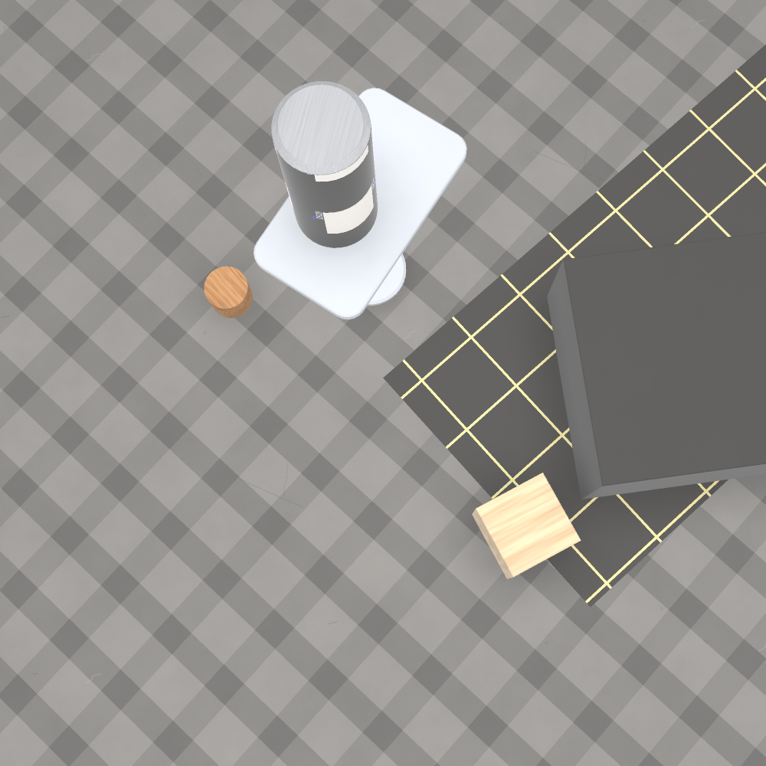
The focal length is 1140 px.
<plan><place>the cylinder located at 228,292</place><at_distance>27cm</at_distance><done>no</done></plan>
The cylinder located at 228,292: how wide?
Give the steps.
Depth: about 86.3 cm
Edge pixels: (210, 304), (246, 280)
Apparent span = sqrt((246 - 210)^2 + (304 - 280)^2) = 43 px
Physical span = depth * apparent span / focal length = 86.3 * 43 / 1140 = 3.3 cm
